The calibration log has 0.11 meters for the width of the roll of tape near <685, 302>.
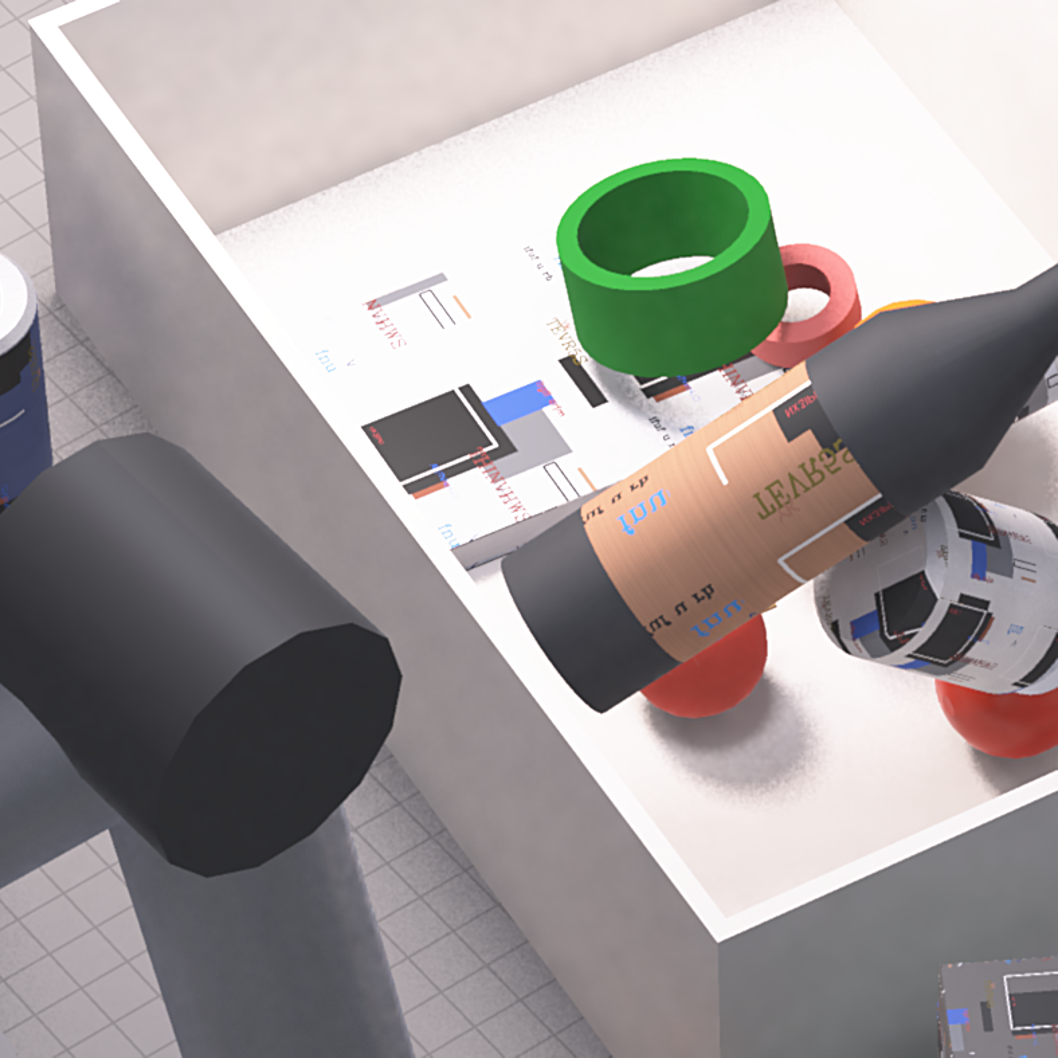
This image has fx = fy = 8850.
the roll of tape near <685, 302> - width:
0.11 meters
